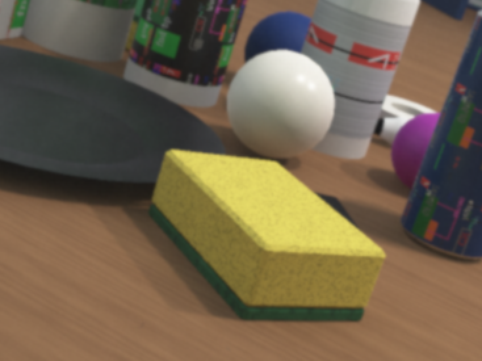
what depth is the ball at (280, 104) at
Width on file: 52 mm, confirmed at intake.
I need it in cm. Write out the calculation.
Actual size ≈ 5.2 cm (given)
Edges: (227, 104), (334, 104)
Apparent size = 334 − 227 = 107 px
Focal length ≈ 1020 px
Depth = focal length × actual size ÷ apparent size = 1020 × 5.2 ÷ 107 = 49.6 cm
